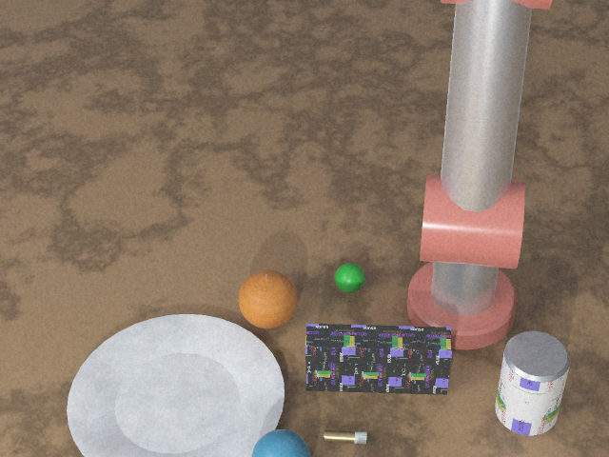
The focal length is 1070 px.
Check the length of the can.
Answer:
~12.4 centimetres
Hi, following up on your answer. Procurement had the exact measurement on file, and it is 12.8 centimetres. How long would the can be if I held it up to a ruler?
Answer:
12.8 centimetres
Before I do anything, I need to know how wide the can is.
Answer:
~7.4 centimetres
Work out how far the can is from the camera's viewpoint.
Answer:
~123.1 centimetres
